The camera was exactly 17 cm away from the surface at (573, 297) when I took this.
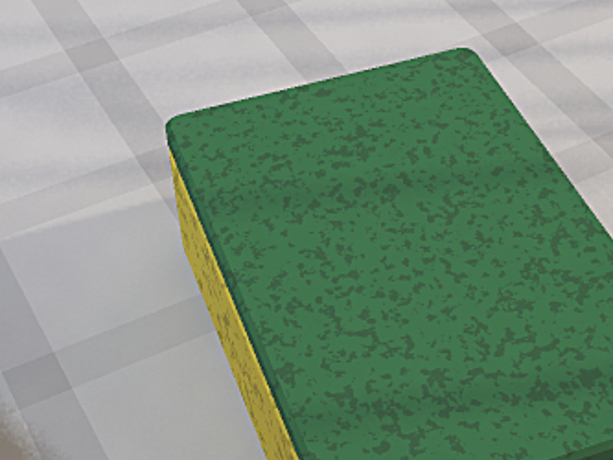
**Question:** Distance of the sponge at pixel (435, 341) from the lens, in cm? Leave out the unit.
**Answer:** 16.6

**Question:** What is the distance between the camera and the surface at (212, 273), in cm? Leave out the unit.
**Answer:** 18.9

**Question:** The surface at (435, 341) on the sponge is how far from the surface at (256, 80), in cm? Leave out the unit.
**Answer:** 9.7

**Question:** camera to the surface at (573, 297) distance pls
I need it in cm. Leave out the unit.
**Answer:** 17

